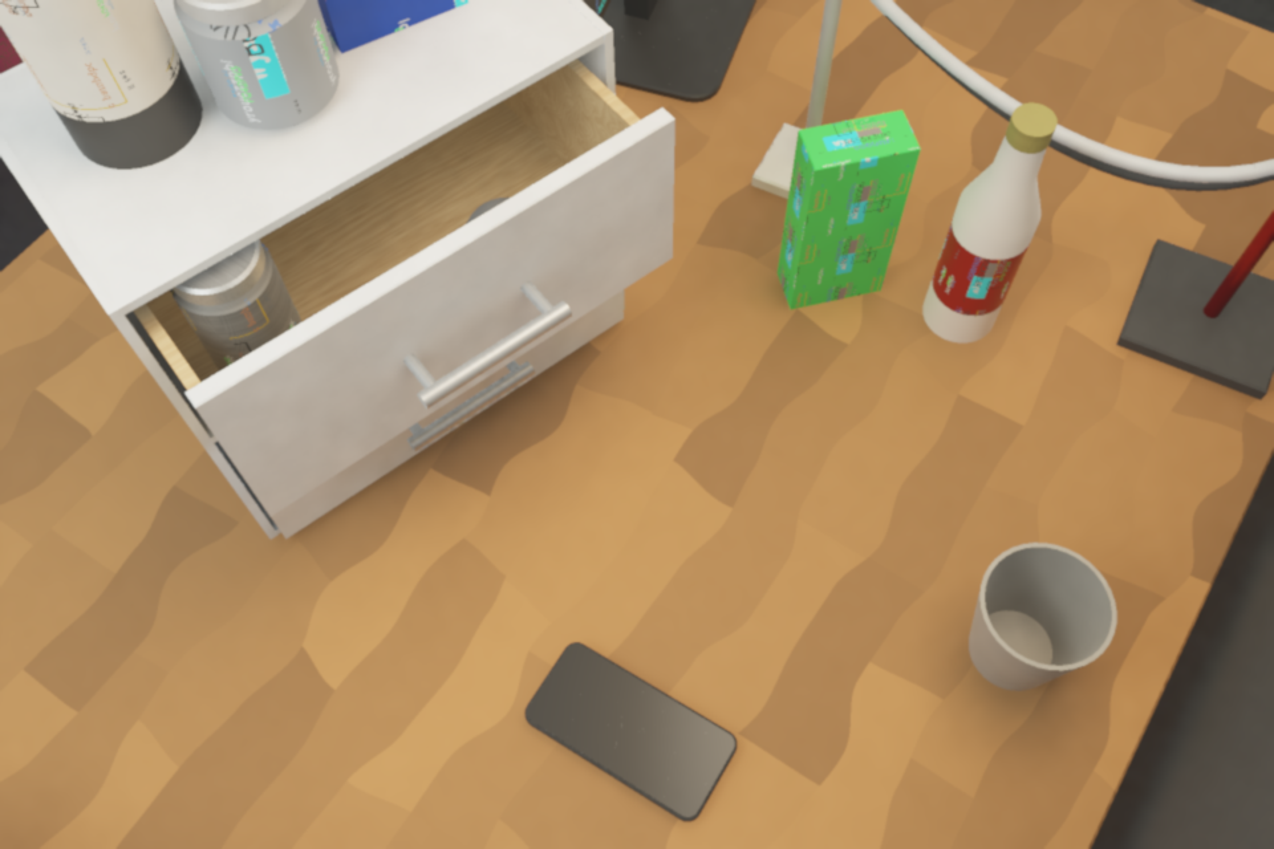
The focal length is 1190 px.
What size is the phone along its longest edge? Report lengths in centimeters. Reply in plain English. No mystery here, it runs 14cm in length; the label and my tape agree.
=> 14cm.
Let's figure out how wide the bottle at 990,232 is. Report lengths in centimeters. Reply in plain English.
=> 6cm
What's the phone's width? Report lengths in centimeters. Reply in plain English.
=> 7cm wide.
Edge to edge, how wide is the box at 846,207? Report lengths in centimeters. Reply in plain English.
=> 9cm wide.
